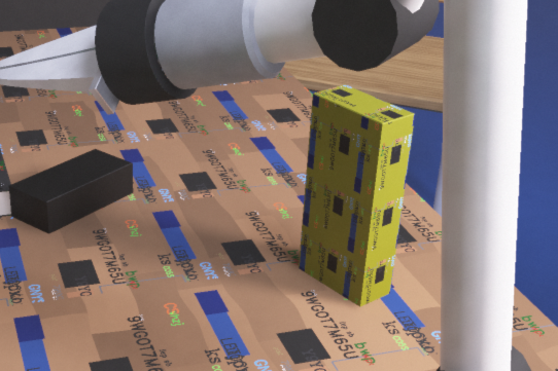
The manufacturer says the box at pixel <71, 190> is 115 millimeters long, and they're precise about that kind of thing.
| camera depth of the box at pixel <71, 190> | 826 millimeters |
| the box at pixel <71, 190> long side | 115 millimeters |
